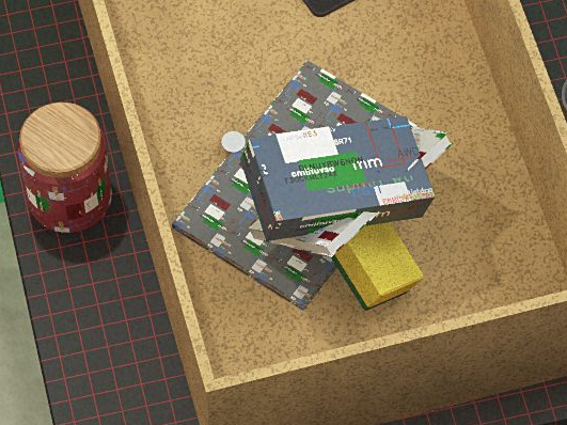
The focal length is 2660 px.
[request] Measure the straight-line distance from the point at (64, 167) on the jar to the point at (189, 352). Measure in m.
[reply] Going straight from the point at (64, 167) on the jar to the point at (189, 352) covers 0.23 m.
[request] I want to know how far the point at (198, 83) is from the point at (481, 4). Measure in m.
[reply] From the point at (198, 83) to the point at (481, 4) it is 0.3 m.
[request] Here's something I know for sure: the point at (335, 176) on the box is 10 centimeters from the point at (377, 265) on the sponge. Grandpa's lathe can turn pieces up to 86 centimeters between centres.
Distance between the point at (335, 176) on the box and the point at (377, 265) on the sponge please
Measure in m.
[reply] Straight-line distance, the point at (335, 176) on the box to the point at (377, 265) on the sponge: 0.1 m.
